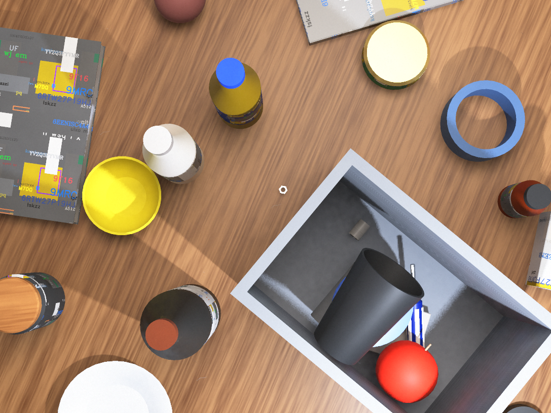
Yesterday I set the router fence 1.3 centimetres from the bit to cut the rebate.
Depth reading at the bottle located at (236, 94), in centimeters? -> Approx. 101.7 centimetres
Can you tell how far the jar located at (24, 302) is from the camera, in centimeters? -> Approx. 106.6 centimetres
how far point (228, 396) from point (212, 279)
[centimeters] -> Approx. 15.2 centimetres
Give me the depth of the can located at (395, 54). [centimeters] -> Approx. 116.6 centimetres
